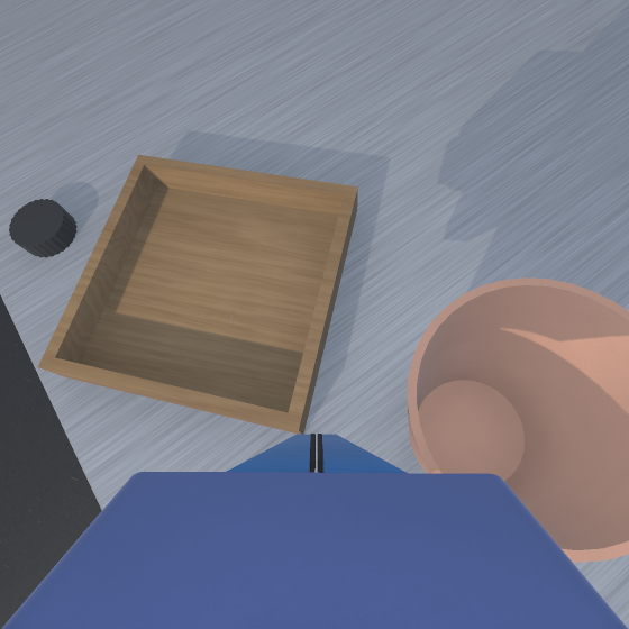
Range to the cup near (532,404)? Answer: Roughly 21.2 centimeters from the viewpoint.
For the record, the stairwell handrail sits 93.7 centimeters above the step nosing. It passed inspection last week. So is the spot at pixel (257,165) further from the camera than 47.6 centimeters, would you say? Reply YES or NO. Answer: NO.
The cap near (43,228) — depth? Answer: The cap near (43,228) sits about 28.3 centimeters away.
